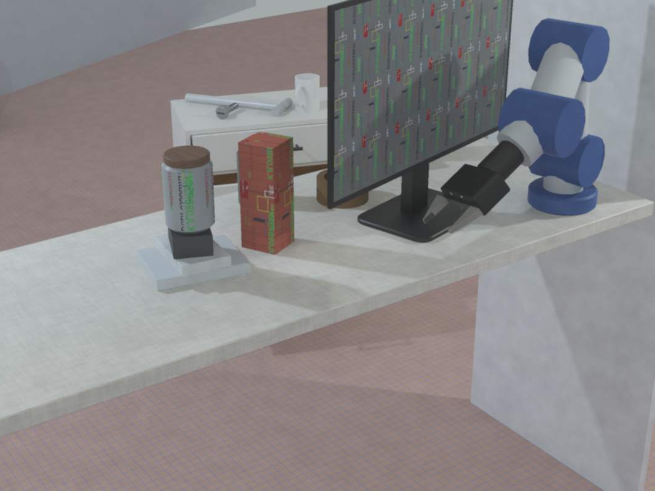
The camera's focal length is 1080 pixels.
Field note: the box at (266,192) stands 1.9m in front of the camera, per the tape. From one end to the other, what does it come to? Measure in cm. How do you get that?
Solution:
Depth ≈ 190.0 cm (your figure)
Edge pixels: (265, 132), (269, 253)
Apparent span = √((269 - 265)² + (253 - 132)²) = 121 px
True span = depth × apparent span / focal length = 190.0 × 121 / 1080 = 21.3 cm
